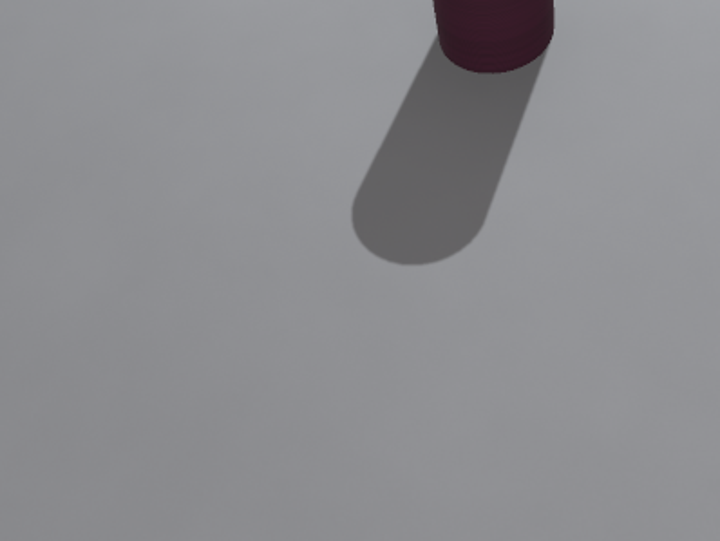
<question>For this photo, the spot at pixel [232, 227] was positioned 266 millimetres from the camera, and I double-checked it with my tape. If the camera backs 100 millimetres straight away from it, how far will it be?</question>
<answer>366 millimetres</answer>
